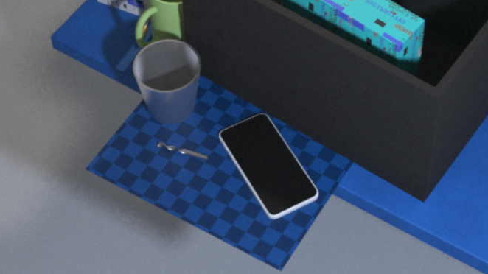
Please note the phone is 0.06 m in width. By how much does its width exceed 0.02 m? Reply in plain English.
That comes to 0.04 m.
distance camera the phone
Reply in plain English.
The phone has a depth from the camera of 1.37 m.
